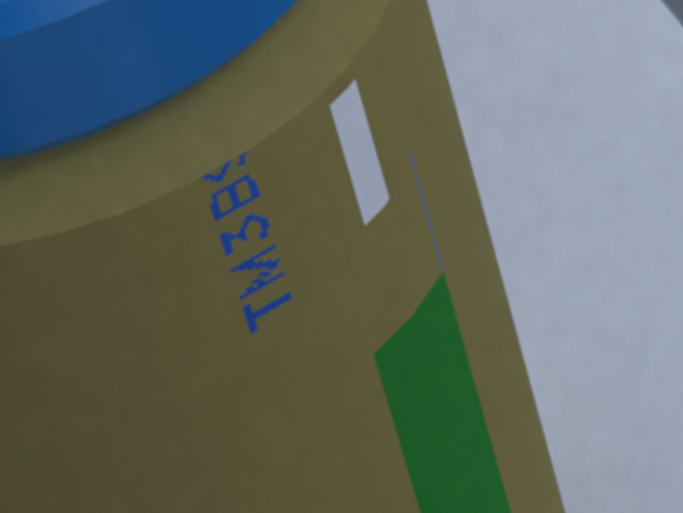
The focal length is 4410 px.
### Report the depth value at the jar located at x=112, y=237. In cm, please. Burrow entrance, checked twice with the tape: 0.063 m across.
36.5

